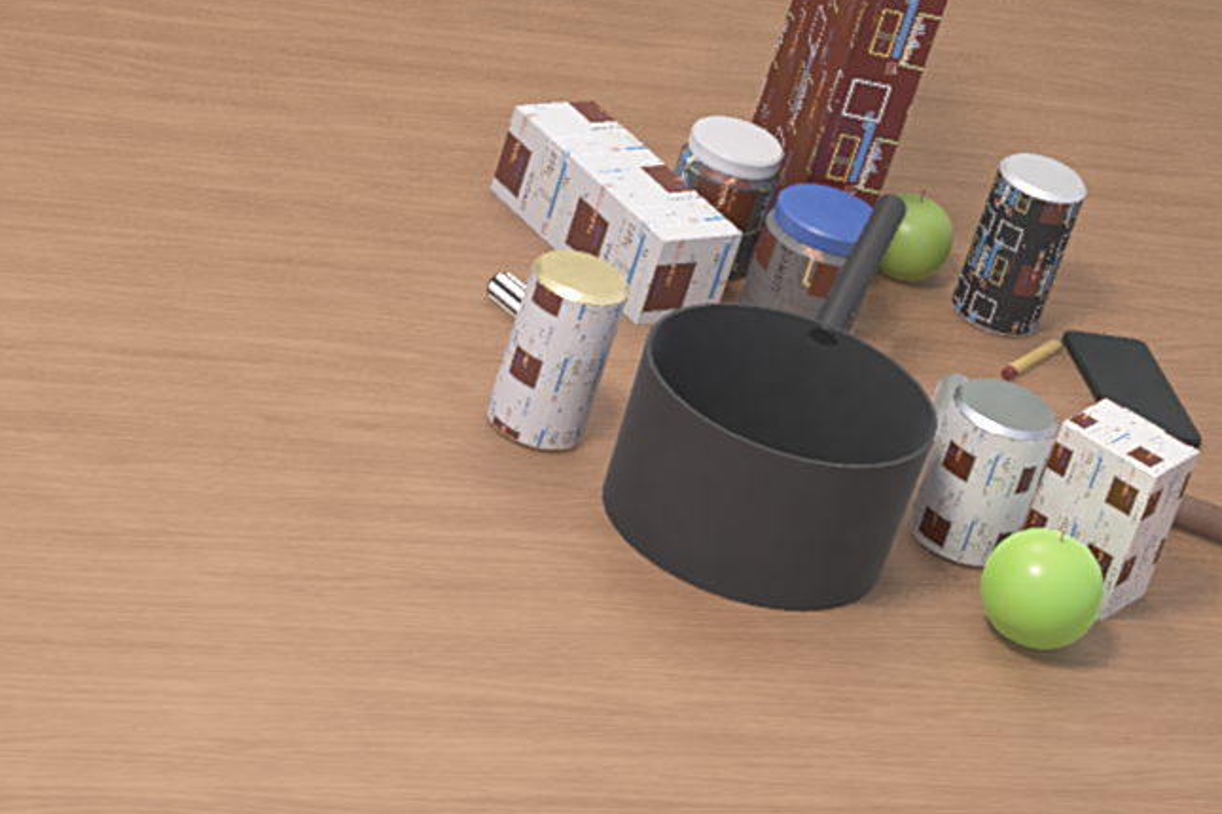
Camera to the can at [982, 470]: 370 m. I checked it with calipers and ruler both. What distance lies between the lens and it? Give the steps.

370 m can't be right, so I'll go by the picture.
Physical span ~ 7.4 cm
Opposite edges: (930, 454), (1033, 492)
Apparent span = sqrt((1033 - 930)**2 + (492 - 454)**2) = 110 px
Focal length ~ 5540 px
Depth = focal length * physical span / apparent span = 5540 * 7.4 / 110 = 372.7 cm
